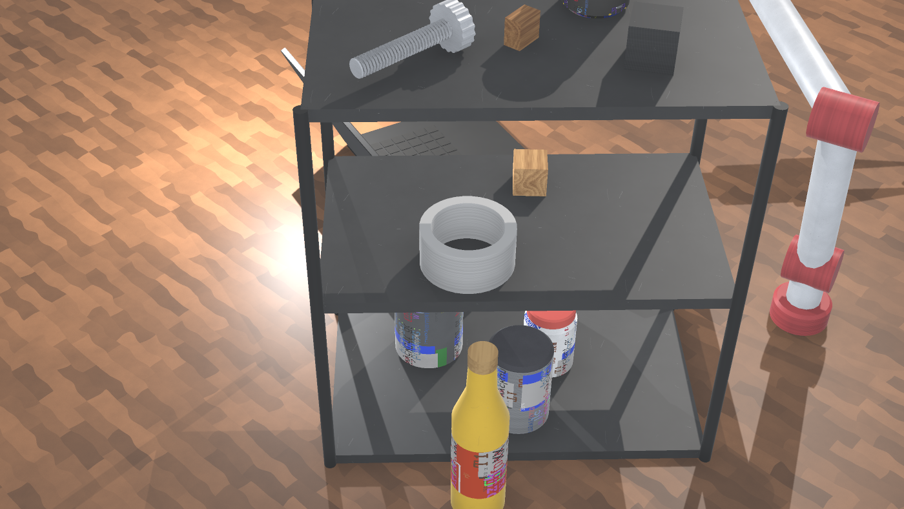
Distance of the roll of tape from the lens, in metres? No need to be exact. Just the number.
1.23
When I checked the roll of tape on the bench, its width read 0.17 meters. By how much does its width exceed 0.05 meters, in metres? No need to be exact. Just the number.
0.12
